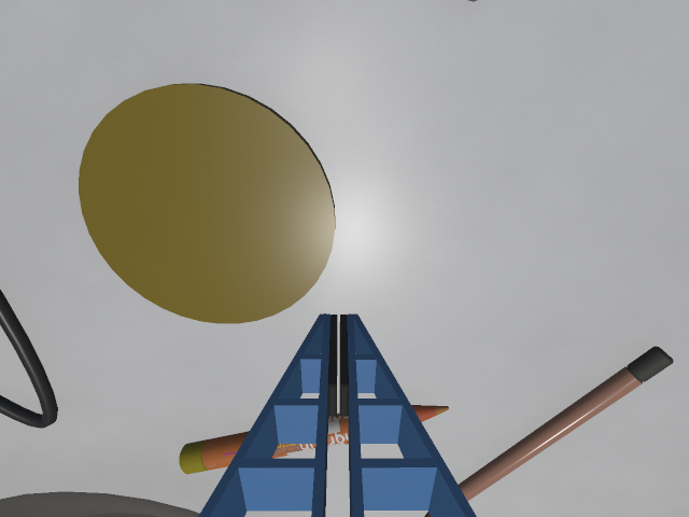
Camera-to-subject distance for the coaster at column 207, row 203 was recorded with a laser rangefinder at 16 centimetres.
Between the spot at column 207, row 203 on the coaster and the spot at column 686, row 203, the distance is 20 centimetres.
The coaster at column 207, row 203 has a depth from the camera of 16 centimetres.
